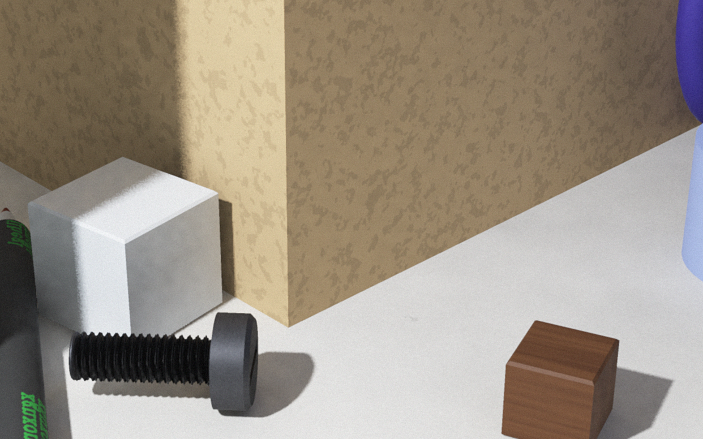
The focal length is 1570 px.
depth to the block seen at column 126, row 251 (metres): 0.374
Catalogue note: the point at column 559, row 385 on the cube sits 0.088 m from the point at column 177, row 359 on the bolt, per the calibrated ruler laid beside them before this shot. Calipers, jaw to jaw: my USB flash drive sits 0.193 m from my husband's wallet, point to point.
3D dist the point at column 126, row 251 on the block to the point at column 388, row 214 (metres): 0.076
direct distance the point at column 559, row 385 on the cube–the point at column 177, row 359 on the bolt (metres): 0.088
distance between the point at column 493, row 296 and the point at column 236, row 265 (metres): 0.069
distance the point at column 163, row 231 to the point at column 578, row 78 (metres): 0.141
